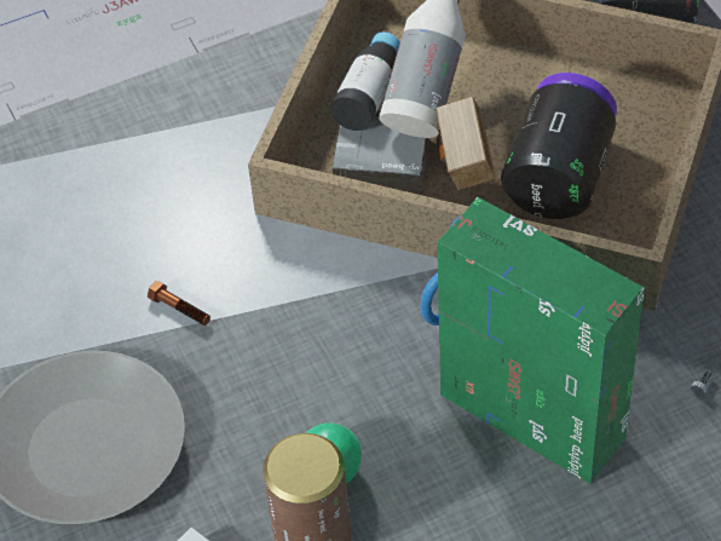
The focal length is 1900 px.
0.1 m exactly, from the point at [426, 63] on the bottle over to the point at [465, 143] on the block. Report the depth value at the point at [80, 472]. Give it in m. 1.79 m
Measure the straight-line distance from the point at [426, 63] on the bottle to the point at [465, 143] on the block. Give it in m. 0.1 m
